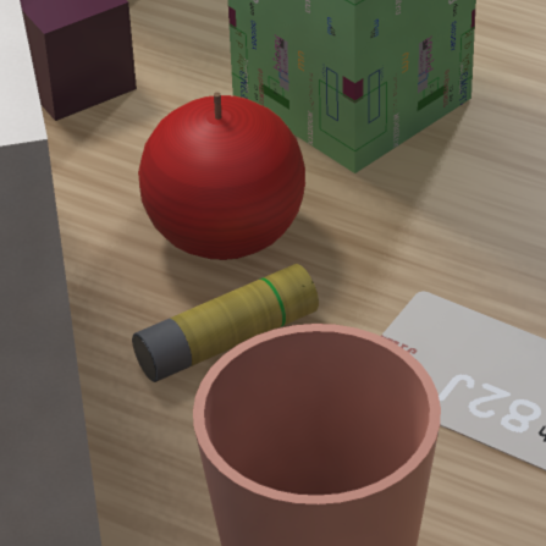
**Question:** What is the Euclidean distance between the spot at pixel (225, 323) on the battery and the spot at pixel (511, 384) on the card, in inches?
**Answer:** 3.9 inches.

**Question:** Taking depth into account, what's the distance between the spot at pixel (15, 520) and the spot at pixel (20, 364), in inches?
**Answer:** 2.3 inches.

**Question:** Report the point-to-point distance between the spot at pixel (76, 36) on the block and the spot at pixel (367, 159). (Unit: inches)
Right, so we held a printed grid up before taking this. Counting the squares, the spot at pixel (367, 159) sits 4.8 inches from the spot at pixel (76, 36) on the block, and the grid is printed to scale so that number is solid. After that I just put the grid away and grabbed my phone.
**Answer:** 4.8 inches.

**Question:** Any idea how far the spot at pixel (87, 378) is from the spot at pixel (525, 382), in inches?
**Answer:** 5.9 inches.

